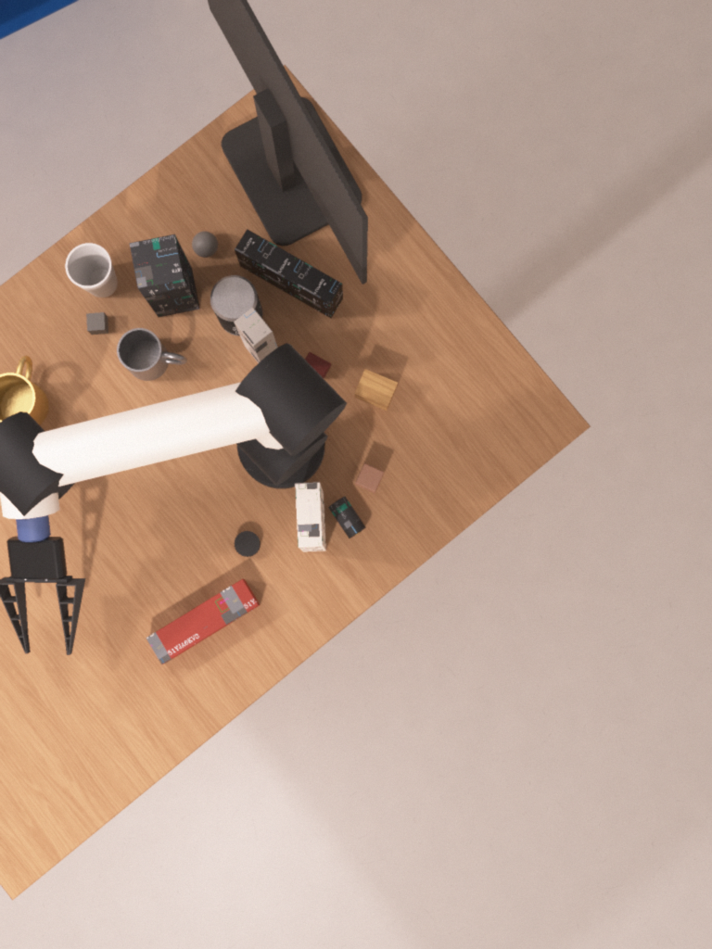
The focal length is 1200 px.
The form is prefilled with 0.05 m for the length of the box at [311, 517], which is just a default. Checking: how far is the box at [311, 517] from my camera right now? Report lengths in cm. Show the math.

Physical span ≈ 10.4 cm
Edge pixels: (309, 483), (312, 551)
Apparent span = √((312 - 309)² + (551 - 483)²) = 68 px
Distance from the camera = focal length × physical span / apparent span = 1200 × 10.4 / 68 = 183.5 cm
